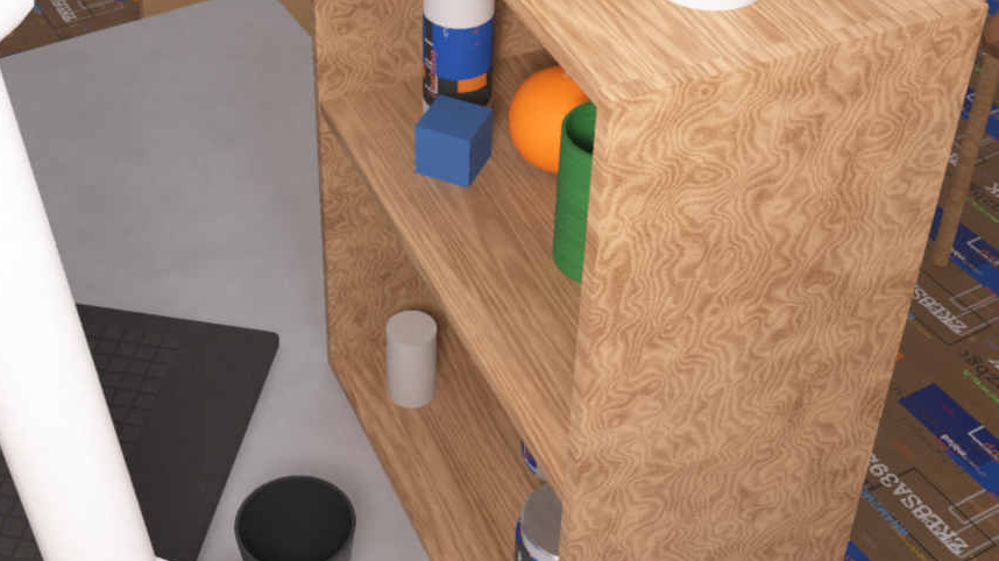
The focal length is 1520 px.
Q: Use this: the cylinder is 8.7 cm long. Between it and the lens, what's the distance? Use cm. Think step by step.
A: Real span = 8.7 cm, as given
Edges: (411, 311), (411, 407)
Apparent span = 407 − 311 = 96 px
Distance = focal length × real span ÷ apparent span = 1520 × 8.7 ÷ 96 = 137.7 cm
